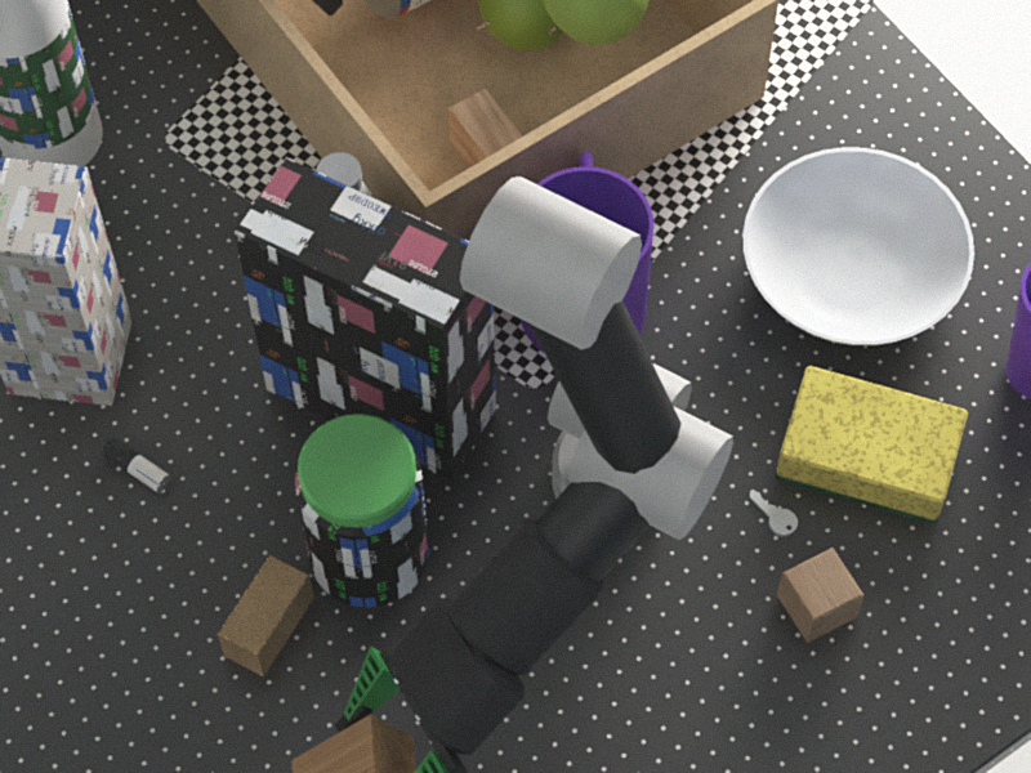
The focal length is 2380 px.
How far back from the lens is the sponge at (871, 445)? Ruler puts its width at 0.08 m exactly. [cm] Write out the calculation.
Actual size: about 8.0 cm (as stated)
Endpoints: (855, 501), (887, 388)
Size in pixels = sqrt((887 - 855)^2 + (501 - 388)^2) = 117 px
Distance = focal length * actual size / size in pixels = 2380 * 8.0 / 117 = 162.7 cm
